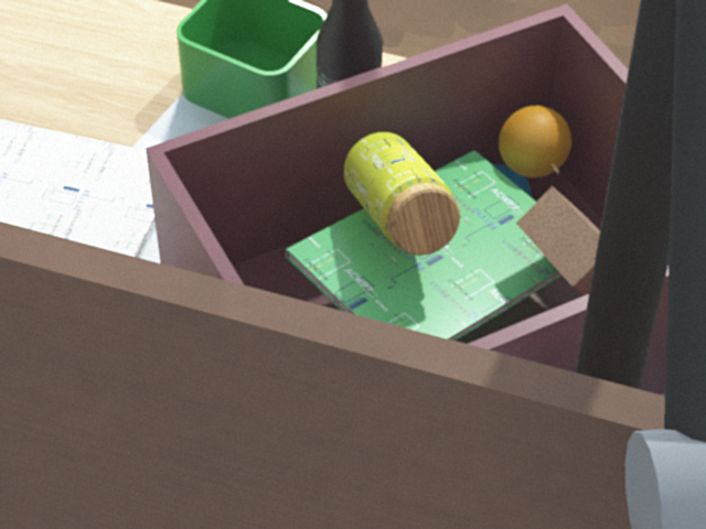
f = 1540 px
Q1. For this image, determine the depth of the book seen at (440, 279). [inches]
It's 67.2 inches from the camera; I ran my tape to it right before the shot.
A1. 67.2

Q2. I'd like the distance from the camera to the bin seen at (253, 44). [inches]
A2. 83.3

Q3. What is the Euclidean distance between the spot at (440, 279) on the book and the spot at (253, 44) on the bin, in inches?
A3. 22.4

